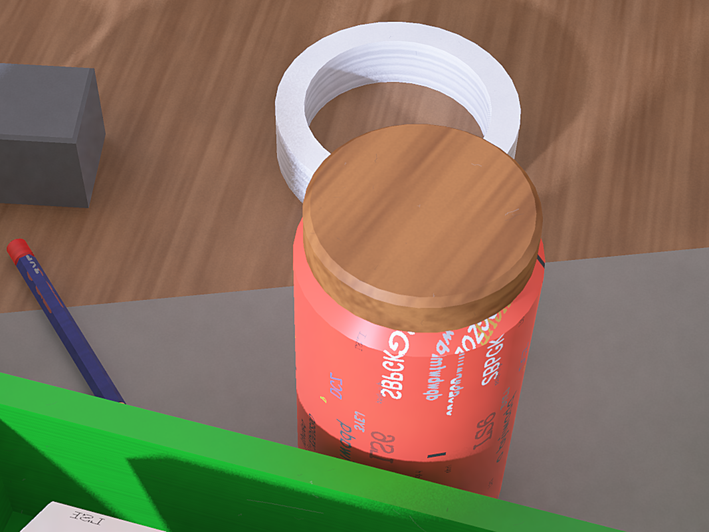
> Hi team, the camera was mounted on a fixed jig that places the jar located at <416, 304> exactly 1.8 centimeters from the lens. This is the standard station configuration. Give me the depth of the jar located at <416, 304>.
It looks closer to 36.5 centimeters, so I'd double-check that 1.8 centimeters.
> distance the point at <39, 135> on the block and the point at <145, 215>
5.5 centimeters
